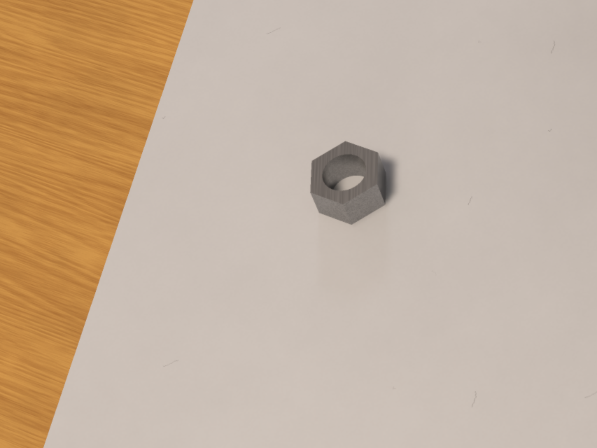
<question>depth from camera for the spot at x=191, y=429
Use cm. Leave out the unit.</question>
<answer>60.9</answer>
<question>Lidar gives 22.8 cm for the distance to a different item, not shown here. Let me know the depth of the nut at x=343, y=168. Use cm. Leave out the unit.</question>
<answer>64.2</answer>
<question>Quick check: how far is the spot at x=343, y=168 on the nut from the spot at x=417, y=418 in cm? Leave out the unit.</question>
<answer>8.5</answer>
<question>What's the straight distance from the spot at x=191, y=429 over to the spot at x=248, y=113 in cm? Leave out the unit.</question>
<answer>10.8</answer>
